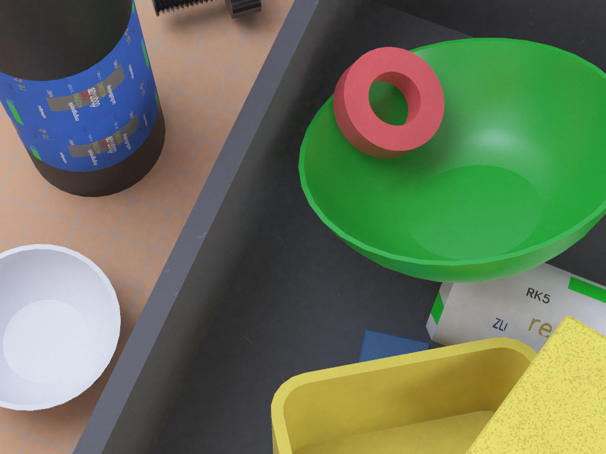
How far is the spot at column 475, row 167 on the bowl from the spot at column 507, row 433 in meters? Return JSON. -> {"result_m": 0.18}
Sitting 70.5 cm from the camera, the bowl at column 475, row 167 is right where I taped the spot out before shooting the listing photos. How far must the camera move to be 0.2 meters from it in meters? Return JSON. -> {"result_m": 0.505}
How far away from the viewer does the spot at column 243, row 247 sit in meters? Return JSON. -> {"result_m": 0.721}
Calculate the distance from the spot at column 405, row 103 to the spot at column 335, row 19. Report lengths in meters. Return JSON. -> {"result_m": 0.068}
